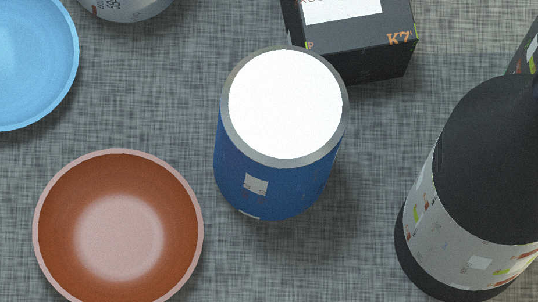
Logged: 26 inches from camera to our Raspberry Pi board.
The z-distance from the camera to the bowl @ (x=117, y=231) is 42.5 inches.
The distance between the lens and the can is 38.2 inches.
